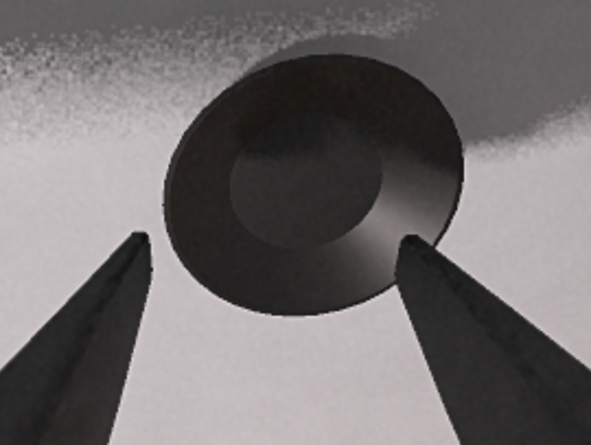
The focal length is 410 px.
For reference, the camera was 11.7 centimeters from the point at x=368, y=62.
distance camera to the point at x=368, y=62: 11.7 centimeters
